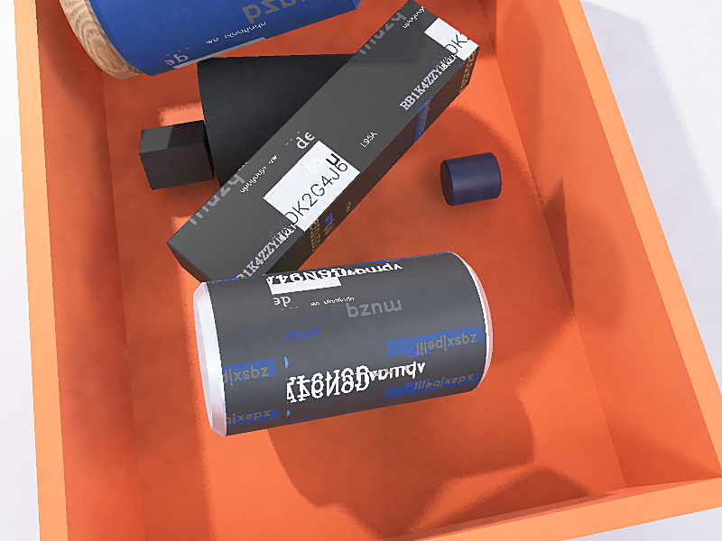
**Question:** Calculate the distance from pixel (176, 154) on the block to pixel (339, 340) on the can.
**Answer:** ~217 mm

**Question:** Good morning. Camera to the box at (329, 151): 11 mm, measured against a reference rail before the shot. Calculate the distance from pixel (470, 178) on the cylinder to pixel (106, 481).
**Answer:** ~271 mm

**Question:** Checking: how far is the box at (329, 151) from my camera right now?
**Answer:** It looks closer to 363 mm, so I'd double-check that 11 mm.

